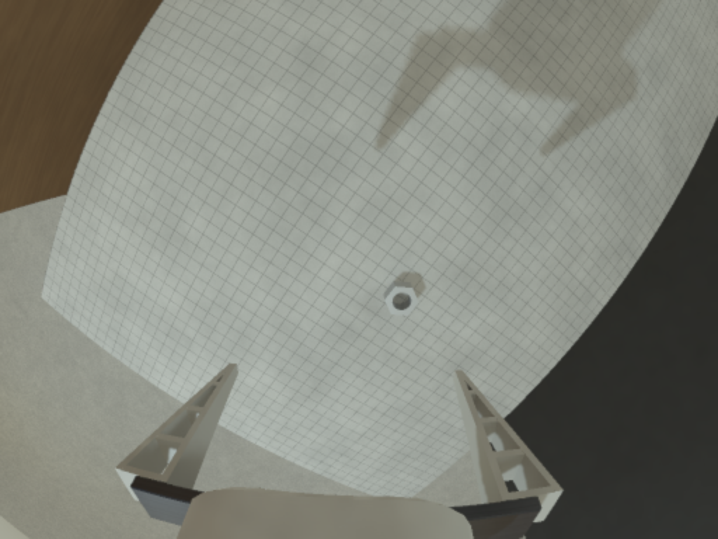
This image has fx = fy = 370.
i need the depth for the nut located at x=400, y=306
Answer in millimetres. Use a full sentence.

The camera is separated from the nut located at x=400, y=306 by 316 mm.

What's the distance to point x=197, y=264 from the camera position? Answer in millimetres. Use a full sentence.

In camera coordinates, point x=197, y=264 has a depth of 307 mm.

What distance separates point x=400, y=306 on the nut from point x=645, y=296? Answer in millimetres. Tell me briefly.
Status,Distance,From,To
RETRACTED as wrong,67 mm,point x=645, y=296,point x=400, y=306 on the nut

Straight-line distance, point x=400, y=306 on the nut to point x=645, y=296: 601 mm.

